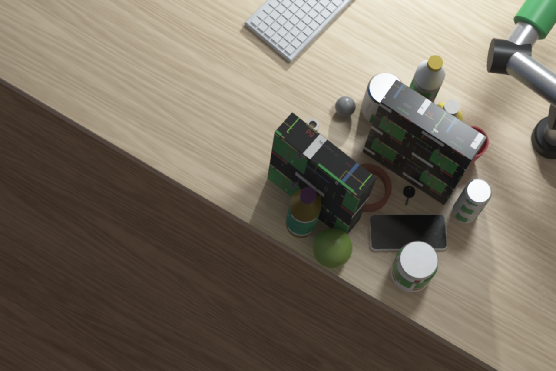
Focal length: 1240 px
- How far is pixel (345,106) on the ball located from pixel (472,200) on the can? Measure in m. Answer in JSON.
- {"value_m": 0.34}
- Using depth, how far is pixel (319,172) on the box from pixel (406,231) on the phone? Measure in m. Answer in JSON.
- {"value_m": 0.31}
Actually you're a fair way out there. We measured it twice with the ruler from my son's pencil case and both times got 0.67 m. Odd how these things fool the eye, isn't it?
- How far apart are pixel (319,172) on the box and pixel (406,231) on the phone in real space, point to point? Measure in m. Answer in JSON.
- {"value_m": 0.67}
